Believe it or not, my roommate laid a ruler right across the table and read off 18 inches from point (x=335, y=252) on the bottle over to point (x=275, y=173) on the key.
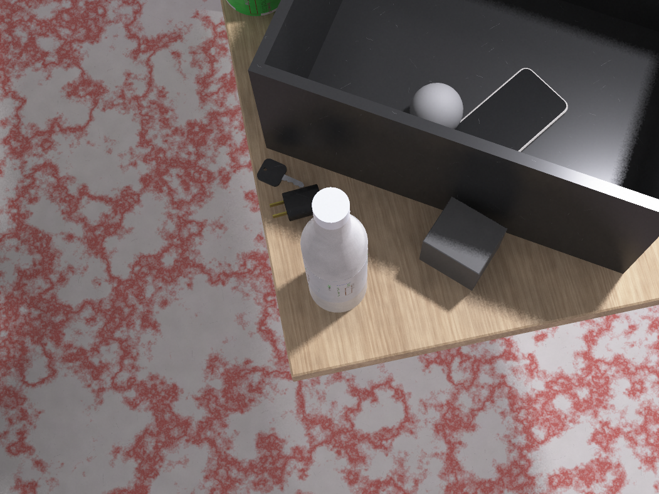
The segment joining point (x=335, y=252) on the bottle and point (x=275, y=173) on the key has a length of 18 inches.
